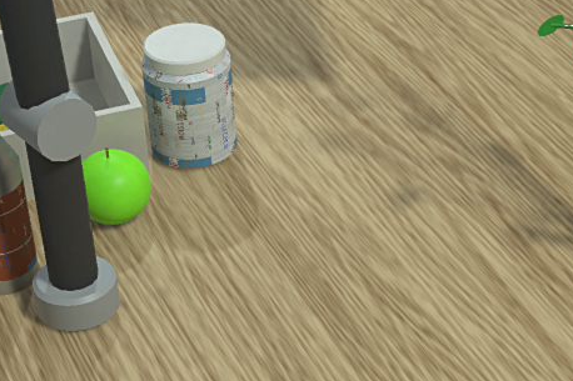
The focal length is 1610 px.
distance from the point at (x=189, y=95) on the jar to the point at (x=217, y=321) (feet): 0.8
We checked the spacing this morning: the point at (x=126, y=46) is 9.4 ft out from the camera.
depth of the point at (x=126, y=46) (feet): 9.4
